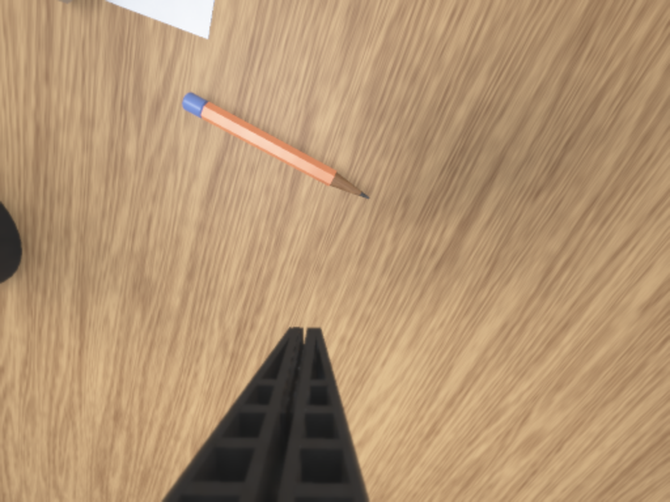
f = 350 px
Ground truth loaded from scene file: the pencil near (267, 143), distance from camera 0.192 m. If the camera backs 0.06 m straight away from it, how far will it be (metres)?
0.252 m.
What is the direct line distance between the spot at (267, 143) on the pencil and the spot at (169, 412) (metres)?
0.244 m.
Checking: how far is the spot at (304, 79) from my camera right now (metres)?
0.187 m.
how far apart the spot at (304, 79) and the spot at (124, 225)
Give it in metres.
0.149 m.
